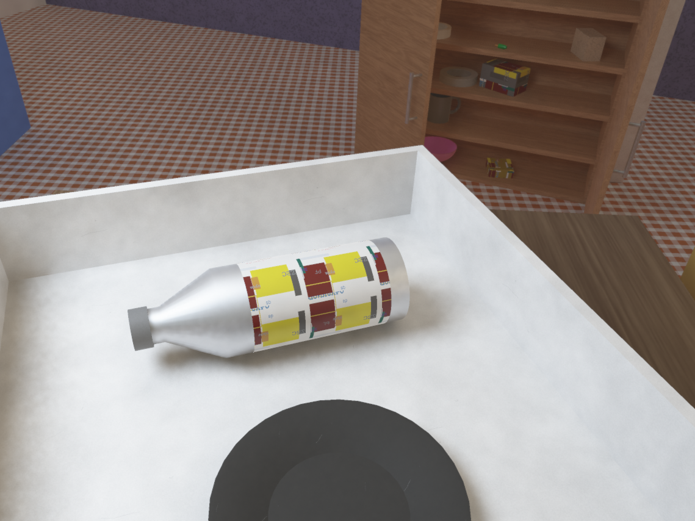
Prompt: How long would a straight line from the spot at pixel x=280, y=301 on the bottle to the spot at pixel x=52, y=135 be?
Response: ~202.4 cm

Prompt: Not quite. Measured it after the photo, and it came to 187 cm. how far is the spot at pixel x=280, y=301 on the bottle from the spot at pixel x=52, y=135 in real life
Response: 187 cm

